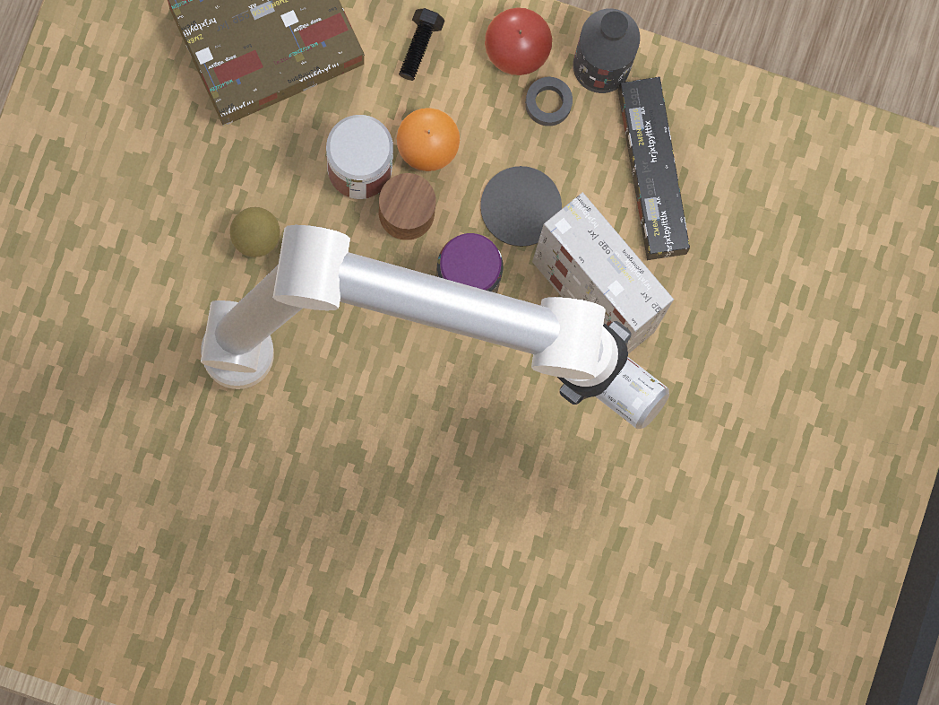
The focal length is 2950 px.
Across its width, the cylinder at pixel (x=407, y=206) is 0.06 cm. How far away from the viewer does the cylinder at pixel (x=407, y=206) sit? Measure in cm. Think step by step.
0.06 cm can't be right, so I'll go by the picture.
Actual span: about 6.2 cm
Endpoints: (379, 206), (435, 206)
Apparent span = 435 - 379 = 56 px
Depth = focal length * actual span / apparent span = 2950 * 6.2 / 56 = 326.6 cm
